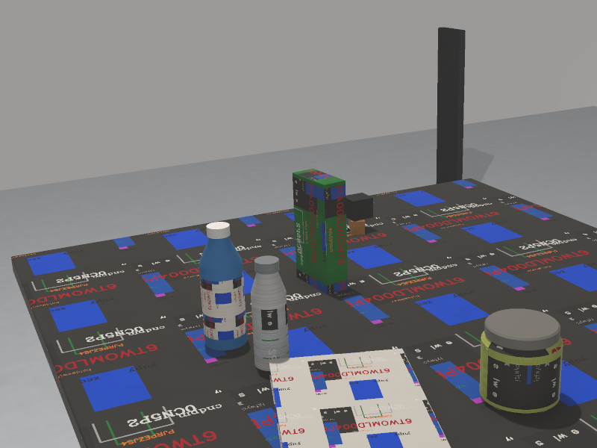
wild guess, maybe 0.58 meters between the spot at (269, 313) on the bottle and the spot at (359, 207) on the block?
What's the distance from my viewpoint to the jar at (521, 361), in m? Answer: 0.946 meters
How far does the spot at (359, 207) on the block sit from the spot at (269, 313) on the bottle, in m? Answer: 0.525 meters
